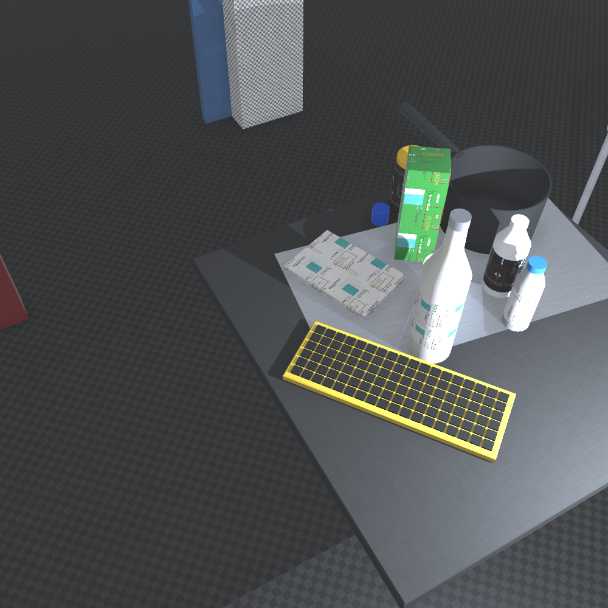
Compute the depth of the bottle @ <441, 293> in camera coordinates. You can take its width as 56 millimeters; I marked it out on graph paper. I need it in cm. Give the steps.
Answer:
Real size = 5.6 cm (your figure)
Edge pixels: (420, 278), (467, 291)
Size in pixels = √((467 - 420)² + (291 - 278)²) = 49 px
Focal length ≈ 680 px
Distance from the camera = focal length · real size / size in pixels = 680 · 5.6 / 49 = 77.7 cm
